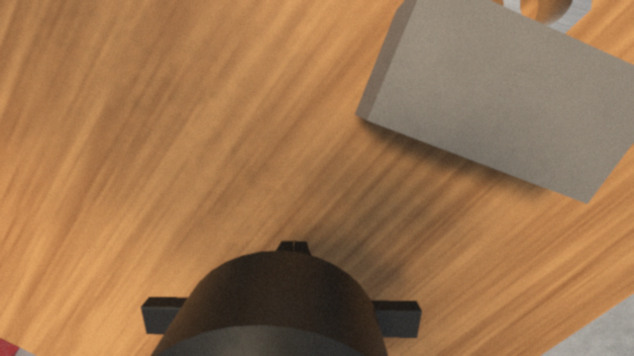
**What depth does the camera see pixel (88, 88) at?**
12.4 cm.

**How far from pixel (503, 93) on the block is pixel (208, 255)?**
16.5 cm.

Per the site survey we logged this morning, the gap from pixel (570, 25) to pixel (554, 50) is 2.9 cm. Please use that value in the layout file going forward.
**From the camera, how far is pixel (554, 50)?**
8.5 cm.

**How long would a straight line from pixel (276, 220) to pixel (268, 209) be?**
0.8 cm.

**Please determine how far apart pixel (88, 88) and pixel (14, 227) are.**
10.1 cm.

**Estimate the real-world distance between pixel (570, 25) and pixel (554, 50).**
2.9 cm.

